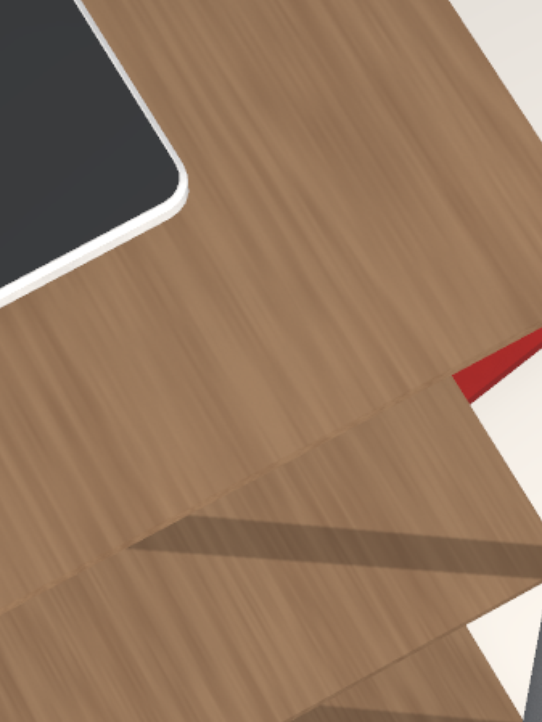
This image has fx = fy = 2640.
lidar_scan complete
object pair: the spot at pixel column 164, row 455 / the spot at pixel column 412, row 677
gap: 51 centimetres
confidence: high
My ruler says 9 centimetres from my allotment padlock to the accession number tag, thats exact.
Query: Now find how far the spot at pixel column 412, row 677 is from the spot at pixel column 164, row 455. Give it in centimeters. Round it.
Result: 51 centimetres.
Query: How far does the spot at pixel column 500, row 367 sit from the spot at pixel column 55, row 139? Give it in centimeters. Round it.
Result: 54 centimetres.
